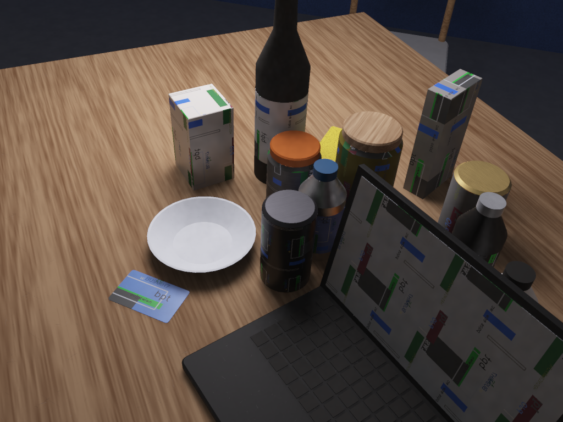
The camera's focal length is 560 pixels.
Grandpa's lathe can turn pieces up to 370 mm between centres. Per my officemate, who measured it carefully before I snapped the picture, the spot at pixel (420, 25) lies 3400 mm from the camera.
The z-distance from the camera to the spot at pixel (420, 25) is 3400 mm.
